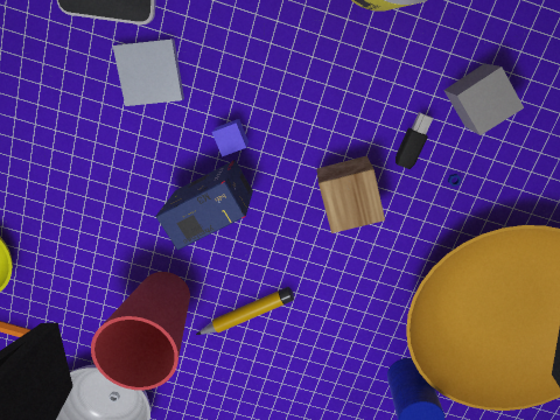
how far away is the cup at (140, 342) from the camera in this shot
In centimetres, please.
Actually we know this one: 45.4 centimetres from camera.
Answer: Based on your figure, 45.4 centimetres.
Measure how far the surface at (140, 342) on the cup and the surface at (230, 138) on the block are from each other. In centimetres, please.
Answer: It comes to 20.4 centimetres.
